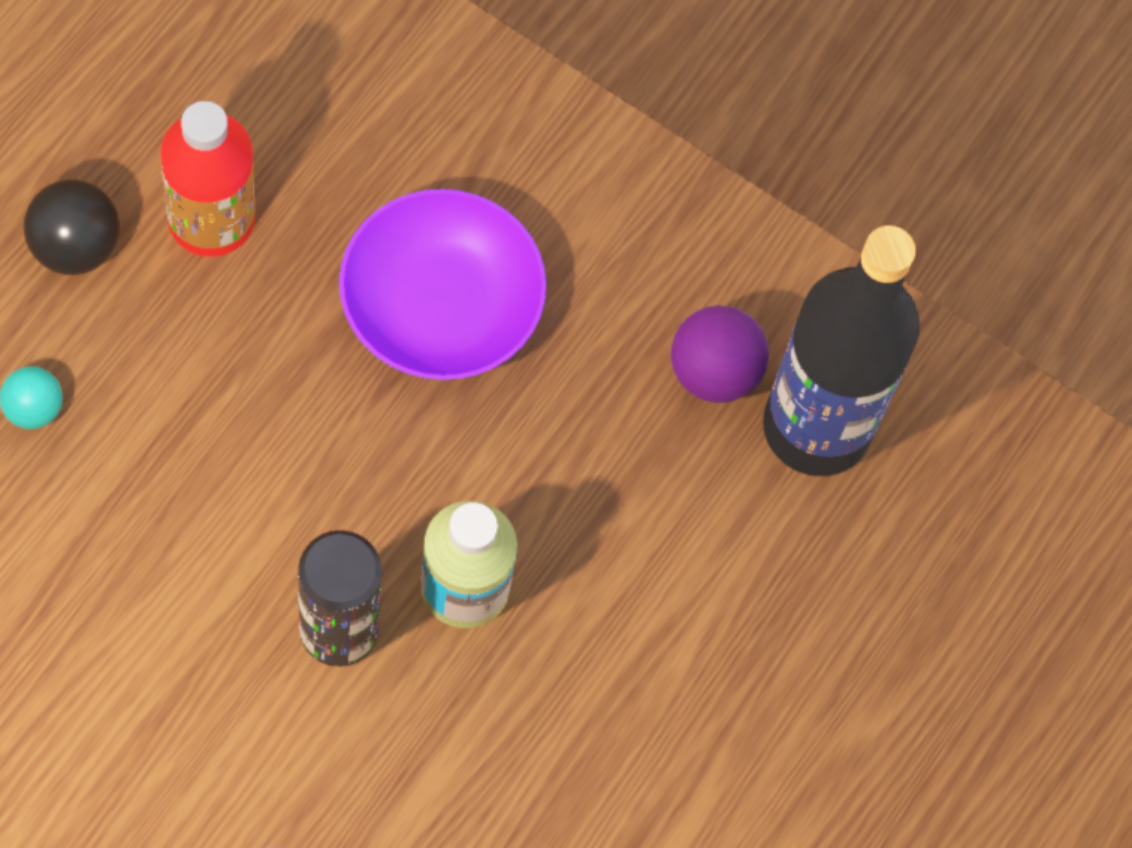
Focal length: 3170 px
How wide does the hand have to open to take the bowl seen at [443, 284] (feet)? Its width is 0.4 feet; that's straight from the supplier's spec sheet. 0.4 feet.
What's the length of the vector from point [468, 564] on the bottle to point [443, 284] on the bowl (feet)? 0.7 feet.
